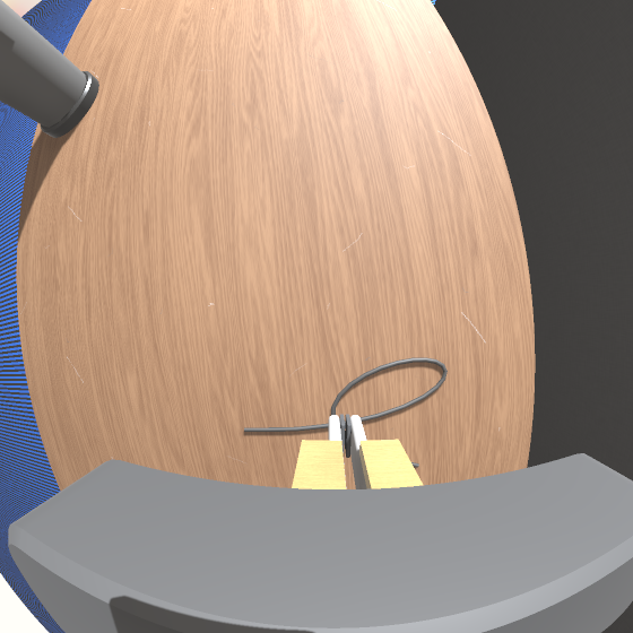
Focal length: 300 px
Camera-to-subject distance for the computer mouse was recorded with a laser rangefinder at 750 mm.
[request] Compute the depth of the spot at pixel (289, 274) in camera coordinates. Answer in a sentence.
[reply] The camera sees the spot at pixel (289, 274) at a depth of 214 mm.
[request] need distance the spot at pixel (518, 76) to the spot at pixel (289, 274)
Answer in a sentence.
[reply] The vector from the spot at pixel (518, 76) to the spot at pixel (289, 274) has a length of 744 mm.
